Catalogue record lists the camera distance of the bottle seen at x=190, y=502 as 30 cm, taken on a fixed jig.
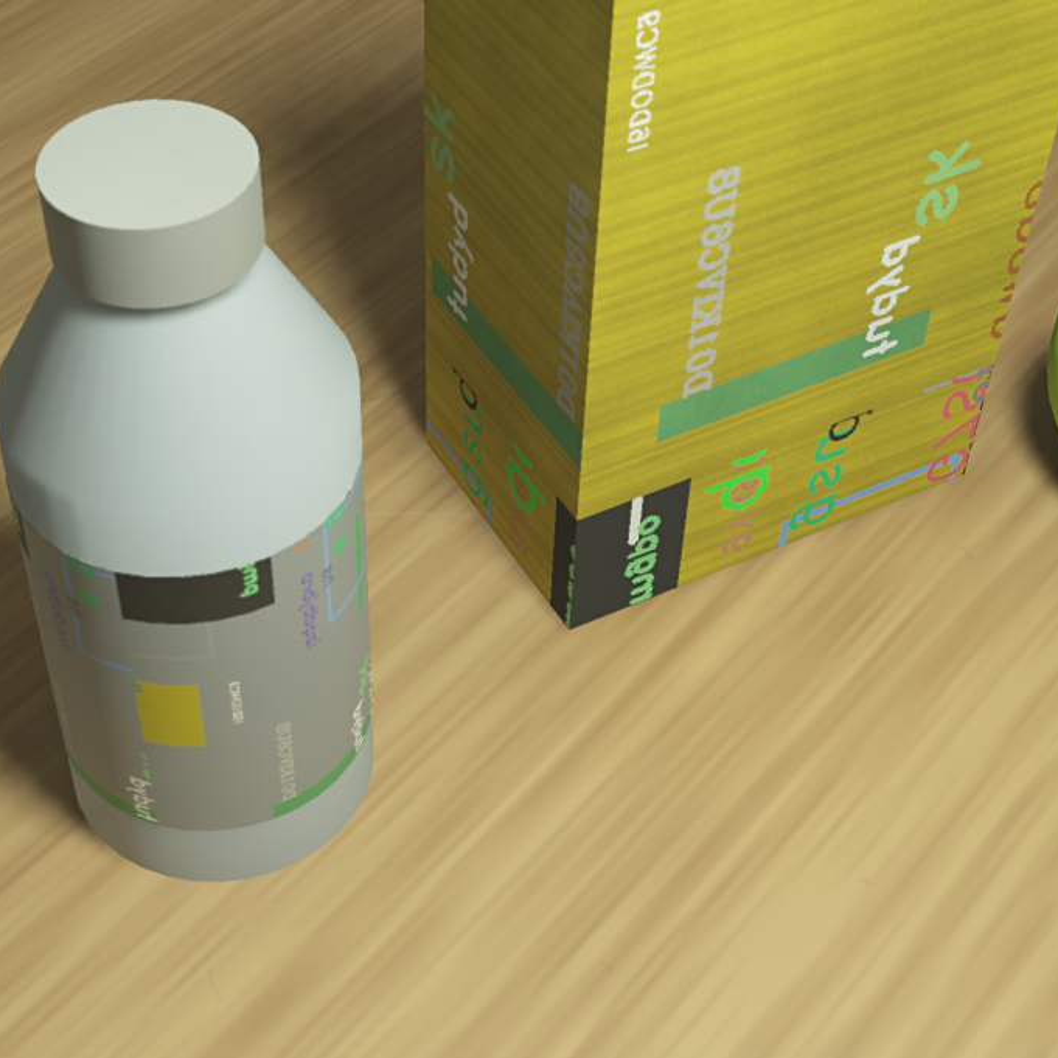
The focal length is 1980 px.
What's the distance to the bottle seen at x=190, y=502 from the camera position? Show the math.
Distance = 30.0 cm (from the question)
There's nothing to calculate: the depth is 30.0 cm.
